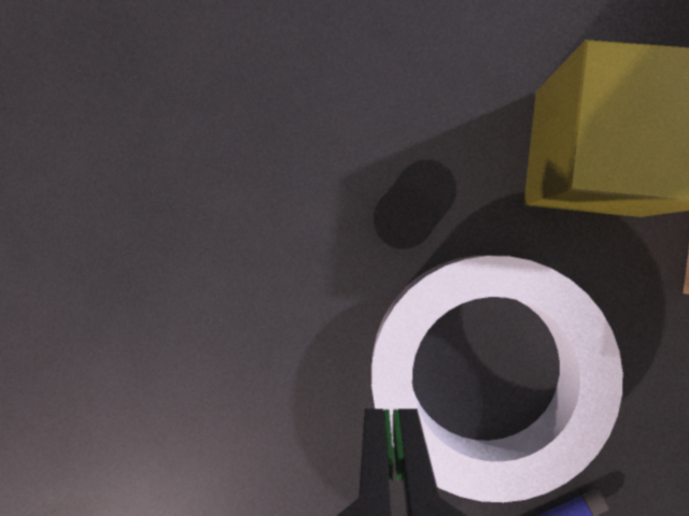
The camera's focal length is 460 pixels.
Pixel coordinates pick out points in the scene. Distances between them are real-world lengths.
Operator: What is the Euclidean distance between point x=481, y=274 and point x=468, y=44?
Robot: 0.118 metres.
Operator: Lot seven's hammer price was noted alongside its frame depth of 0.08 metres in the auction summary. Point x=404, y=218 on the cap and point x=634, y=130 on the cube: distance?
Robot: 0.101 metres.
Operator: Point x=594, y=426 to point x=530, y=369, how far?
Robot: 0.038 metres.
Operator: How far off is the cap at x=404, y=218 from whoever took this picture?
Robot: 0.225 metres.
